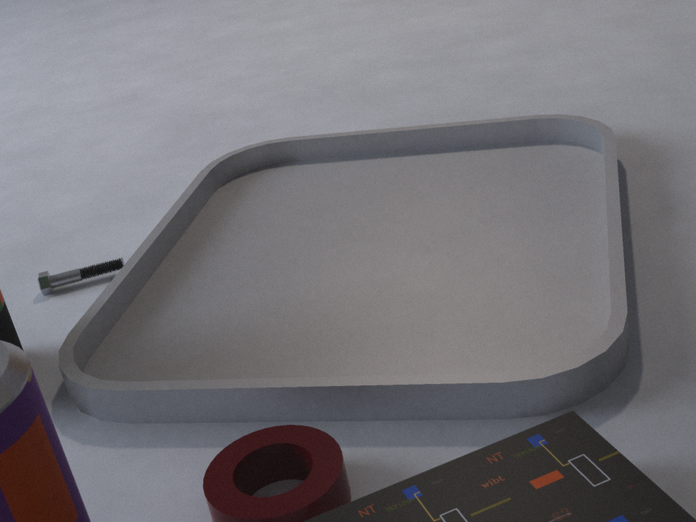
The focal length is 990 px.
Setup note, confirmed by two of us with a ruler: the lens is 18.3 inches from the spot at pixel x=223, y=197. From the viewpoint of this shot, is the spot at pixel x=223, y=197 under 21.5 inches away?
yes
